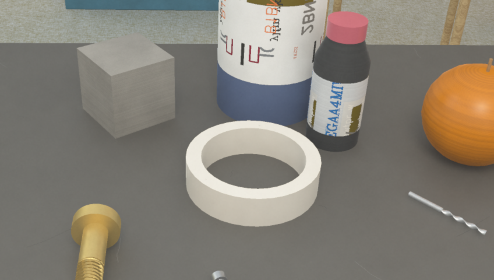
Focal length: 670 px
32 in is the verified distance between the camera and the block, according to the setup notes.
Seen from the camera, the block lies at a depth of 32 in.
